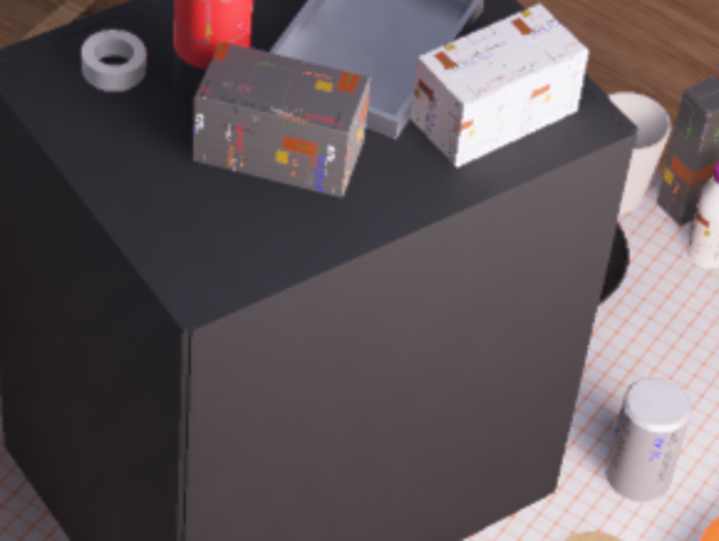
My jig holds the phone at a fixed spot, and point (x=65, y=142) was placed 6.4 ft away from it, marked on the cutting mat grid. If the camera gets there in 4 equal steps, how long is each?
1.6 ft
